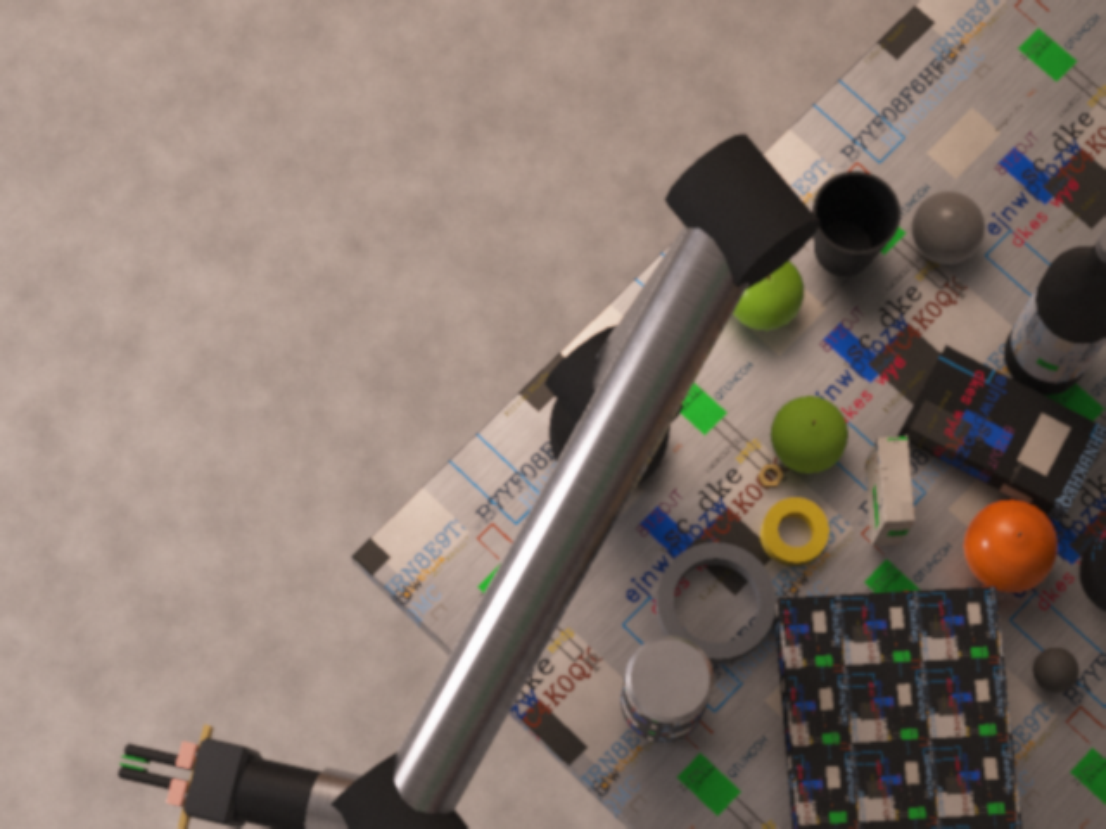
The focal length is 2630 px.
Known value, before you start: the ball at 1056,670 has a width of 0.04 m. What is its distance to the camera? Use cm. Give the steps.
Physical size ≈ 4.0 cm (your figure)
Opposite edges: (1034, 670), (1077, 670)
Size in pixels = 1077 - 1034 = 43 px
Distance from the camera = focal length · physical size / size in pixels = 2630 · 4.0 / 43 = 244.7 cm
